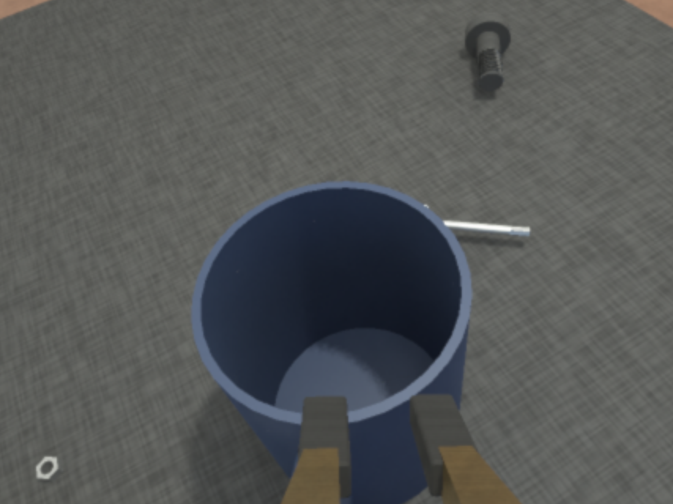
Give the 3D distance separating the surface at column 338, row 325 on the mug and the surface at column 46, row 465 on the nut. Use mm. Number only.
152

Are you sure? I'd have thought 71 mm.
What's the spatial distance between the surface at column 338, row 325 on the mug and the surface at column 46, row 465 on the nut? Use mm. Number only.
152

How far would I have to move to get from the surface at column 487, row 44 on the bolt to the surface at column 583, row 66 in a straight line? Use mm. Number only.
69

